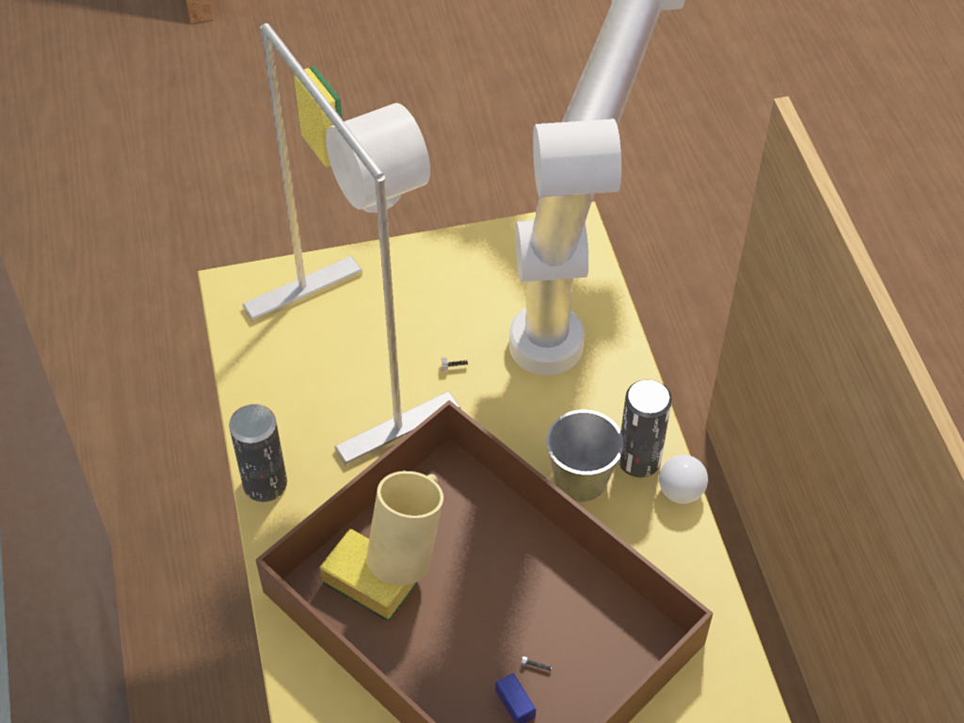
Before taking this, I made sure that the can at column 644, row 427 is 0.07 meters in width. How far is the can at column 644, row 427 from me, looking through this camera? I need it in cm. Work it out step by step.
True size = 7.0 cm (from the question)
Edge pixels: (621, 424), (666, 432)
Size in pixels = √((666 − 621)² + (432 − 424)²) = 46 px
Focal length ≈ 1540 px
Depth = focal length × true size / size in pixels = 1540 × 7.0 / 46 = 234.3 cm
